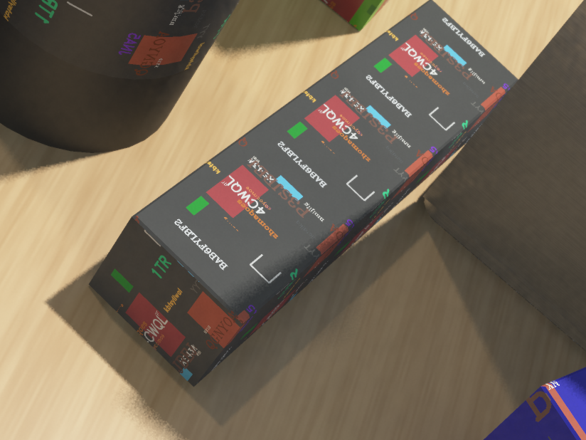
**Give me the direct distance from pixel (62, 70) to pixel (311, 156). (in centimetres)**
8.7 cm

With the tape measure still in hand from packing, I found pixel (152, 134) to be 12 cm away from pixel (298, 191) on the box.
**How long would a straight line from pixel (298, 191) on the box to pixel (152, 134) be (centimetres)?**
12 cm

